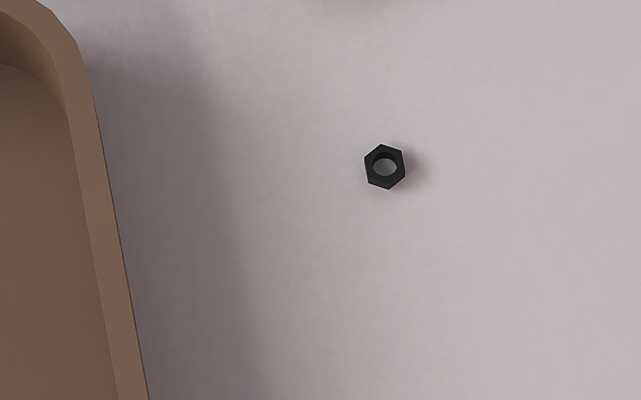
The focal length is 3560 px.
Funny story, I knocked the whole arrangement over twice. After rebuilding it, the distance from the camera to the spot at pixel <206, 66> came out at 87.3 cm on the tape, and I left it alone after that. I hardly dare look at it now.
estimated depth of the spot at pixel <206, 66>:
87.3 cm.
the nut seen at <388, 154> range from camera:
86.2 cm.
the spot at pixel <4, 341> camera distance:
84.9 cm.
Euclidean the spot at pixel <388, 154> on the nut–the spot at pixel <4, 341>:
10.3 cm.
